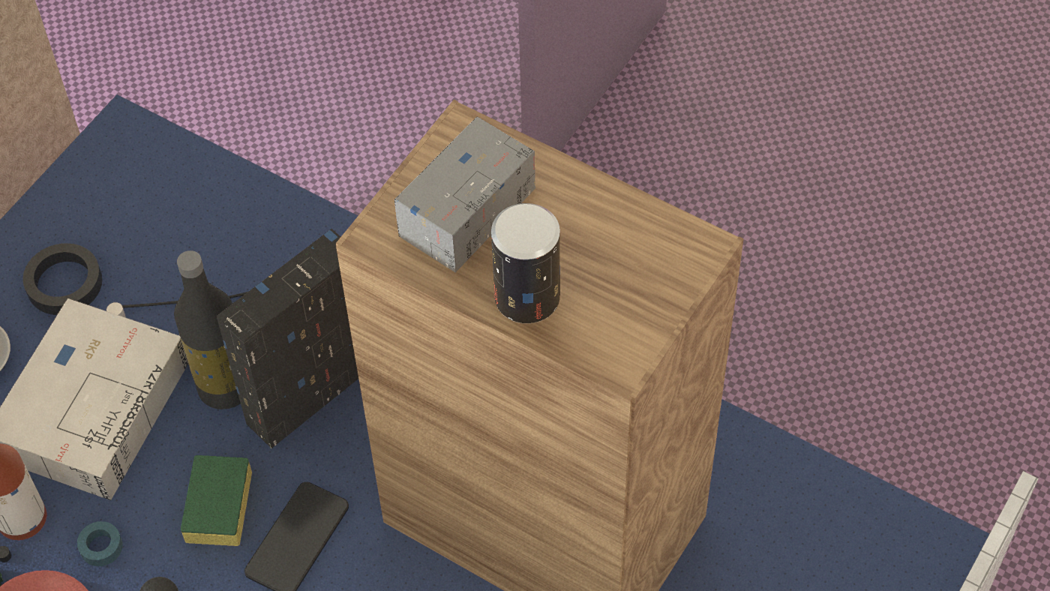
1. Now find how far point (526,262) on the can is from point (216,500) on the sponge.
0.82 meters
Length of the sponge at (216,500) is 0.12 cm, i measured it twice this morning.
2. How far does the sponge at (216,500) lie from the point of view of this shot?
2.48 meters
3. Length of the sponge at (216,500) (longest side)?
It looks closer to 0.12 meters, so I'd double-check that 0.12 cm.
